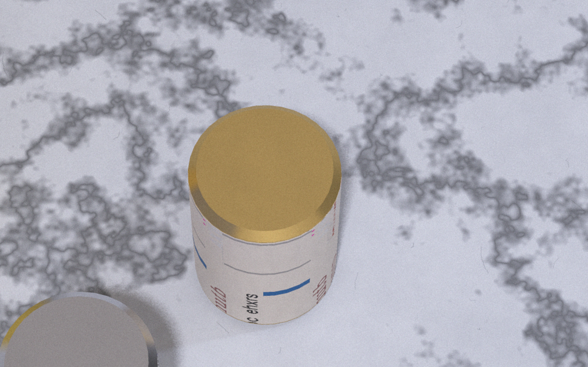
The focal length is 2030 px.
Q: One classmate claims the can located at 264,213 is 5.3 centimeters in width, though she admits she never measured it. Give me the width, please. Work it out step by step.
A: Depth ≈ 98.6 cm
Edge pixels: (190, 214), (338, 214)
Apparent size = 338 - 190 = 148 px
Real size = depth * apparent size / focal length = 98.6 * 148 / 2030 = 7.2 cm
